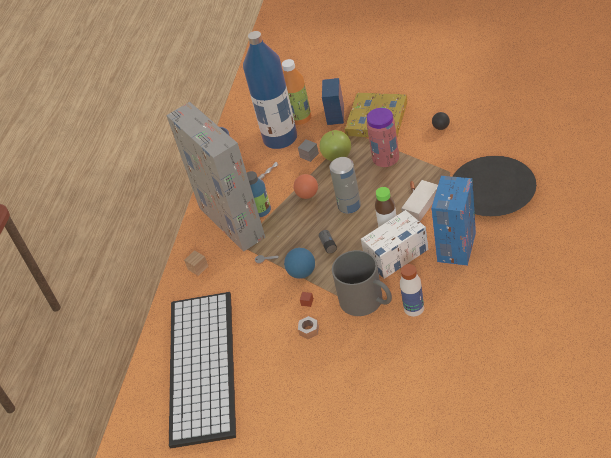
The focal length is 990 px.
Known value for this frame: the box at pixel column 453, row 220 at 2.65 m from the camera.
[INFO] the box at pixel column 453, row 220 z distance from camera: 2.65 m
